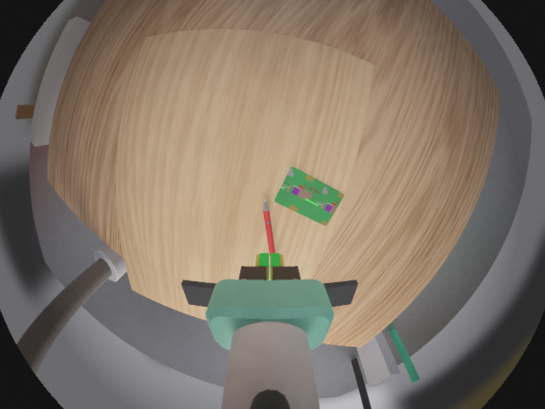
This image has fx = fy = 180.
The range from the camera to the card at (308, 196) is 25 cm.
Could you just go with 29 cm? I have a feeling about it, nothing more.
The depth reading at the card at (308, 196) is 25 cm.
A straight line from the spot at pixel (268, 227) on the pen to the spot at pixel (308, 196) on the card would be 7 cm long.
